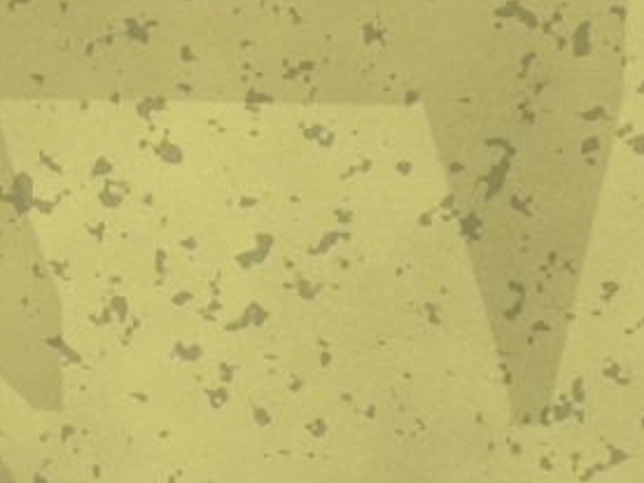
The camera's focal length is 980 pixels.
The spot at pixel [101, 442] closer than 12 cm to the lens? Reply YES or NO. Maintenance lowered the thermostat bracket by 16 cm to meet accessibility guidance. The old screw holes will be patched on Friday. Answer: NO
